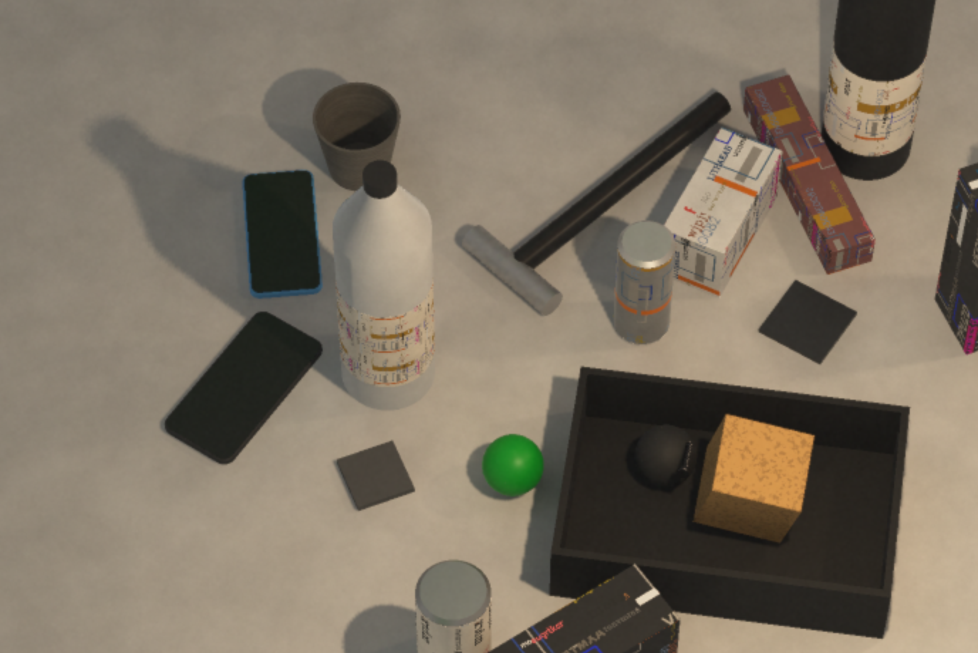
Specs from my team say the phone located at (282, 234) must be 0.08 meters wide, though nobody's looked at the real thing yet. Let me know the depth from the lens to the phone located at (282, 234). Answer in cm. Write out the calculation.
Physical size ≈ 6.8 cm
Edges: (247, 236), (317, 231)
Size in pixels = √((317 - 247)² + (236 - 231)²) = 70 px
Focal length ≈ 3540 px
Depth = focal length · physical size / size in pixels = 3540 · 6.8 / 70 = 343.9 cm
